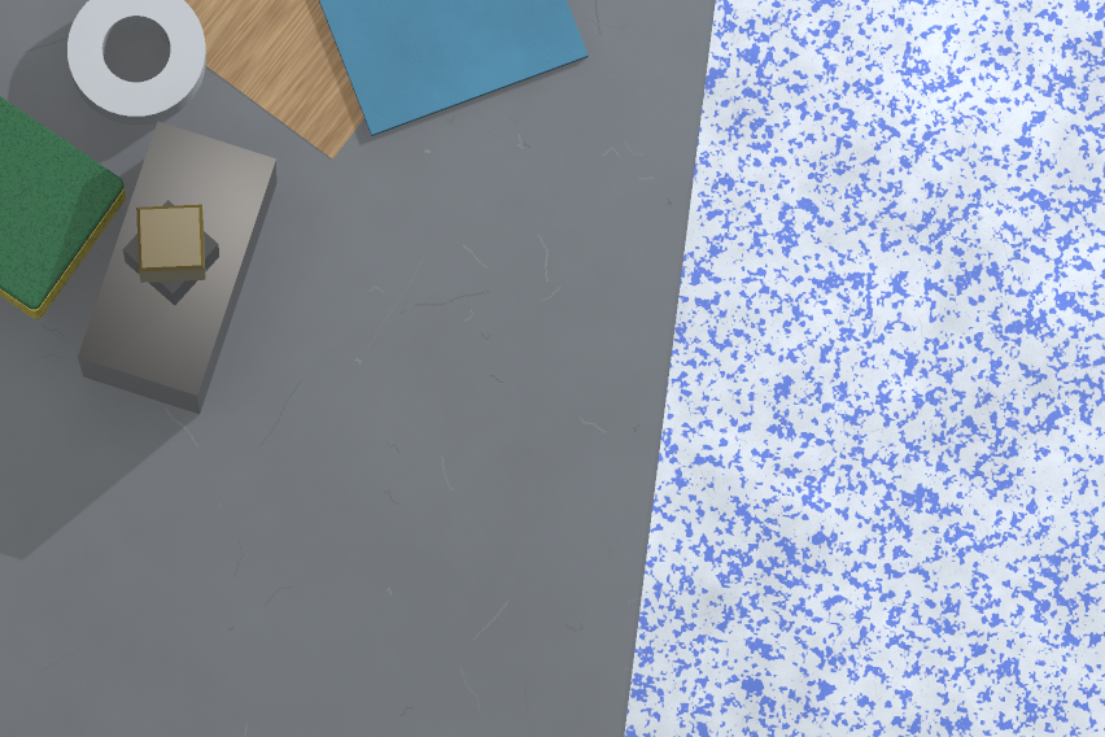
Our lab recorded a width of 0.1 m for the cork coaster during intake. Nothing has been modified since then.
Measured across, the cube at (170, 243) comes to 0.03 m.
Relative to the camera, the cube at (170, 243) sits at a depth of 1.86 m.
